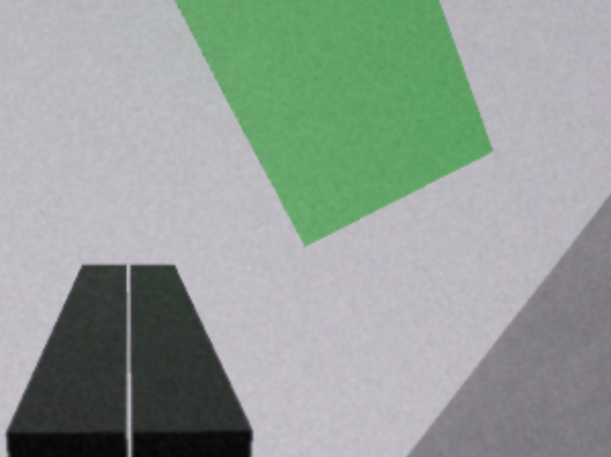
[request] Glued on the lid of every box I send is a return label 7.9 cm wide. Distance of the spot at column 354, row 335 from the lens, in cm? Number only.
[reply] 42
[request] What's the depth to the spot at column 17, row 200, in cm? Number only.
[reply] 34.1
